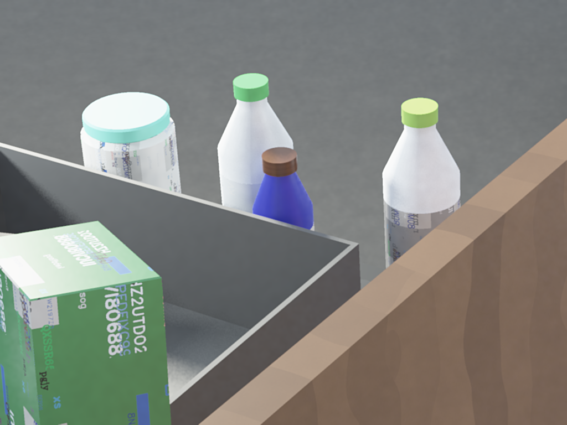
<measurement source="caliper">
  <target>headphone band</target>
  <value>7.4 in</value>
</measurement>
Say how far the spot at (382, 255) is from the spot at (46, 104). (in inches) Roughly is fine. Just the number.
39
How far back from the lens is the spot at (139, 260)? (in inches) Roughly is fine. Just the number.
34
